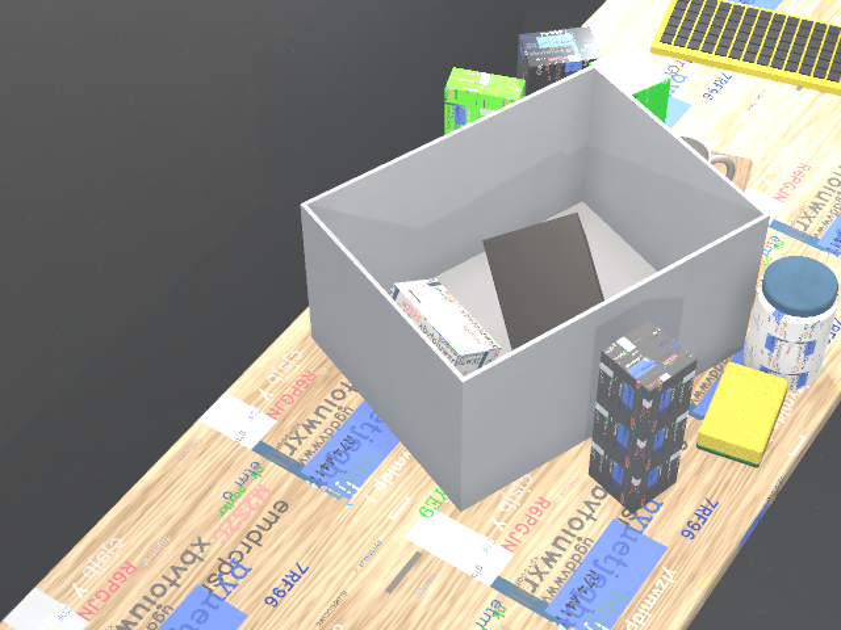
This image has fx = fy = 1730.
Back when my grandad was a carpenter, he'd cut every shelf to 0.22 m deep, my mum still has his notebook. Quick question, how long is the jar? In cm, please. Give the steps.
Distance ≈ 191.4 cm
Edges: (777, 375), (807, 257)
Apparent size = √((807 − 777)² + (375 − 257)²) = 122 px
Physical size = distance × apparent size ÷ focal length = 191.4 × 122 ÷ 1730 = 13.5 cm
